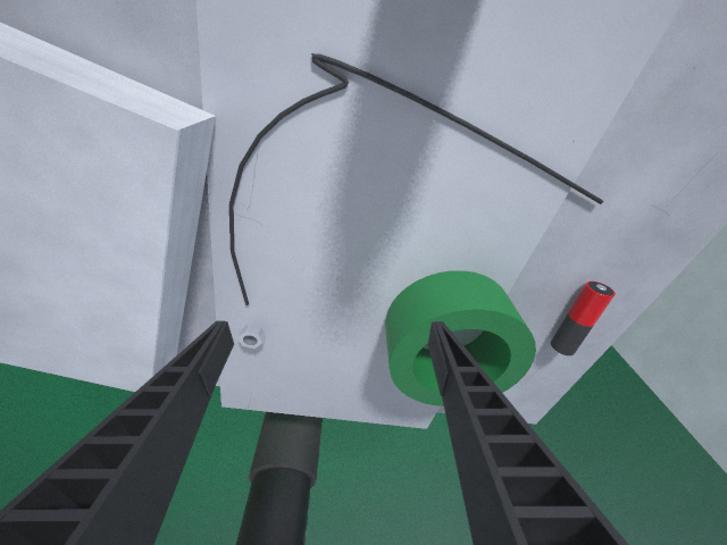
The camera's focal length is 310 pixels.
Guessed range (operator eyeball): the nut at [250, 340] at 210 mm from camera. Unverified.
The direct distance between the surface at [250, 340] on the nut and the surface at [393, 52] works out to 248 mm.
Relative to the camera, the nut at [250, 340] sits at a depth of 288 mm.
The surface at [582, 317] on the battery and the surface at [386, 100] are 233 mm apart.
